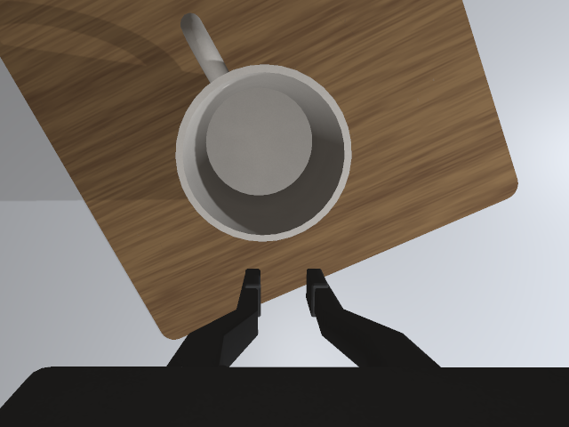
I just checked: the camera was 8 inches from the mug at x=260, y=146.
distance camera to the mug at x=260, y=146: 8 inches
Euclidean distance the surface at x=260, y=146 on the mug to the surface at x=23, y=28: 5 inches
